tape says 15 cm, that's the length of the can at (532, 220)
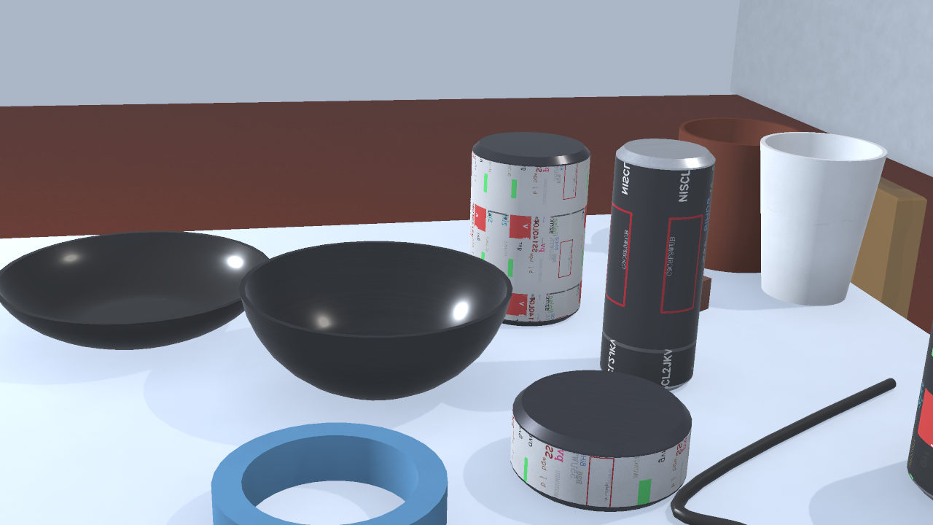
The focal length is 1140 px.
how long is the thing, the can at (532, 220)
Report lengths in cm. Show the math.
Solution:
Actual span = 15.0 cm, as given
No estimate is needed, so the answer is 15.0 cm.
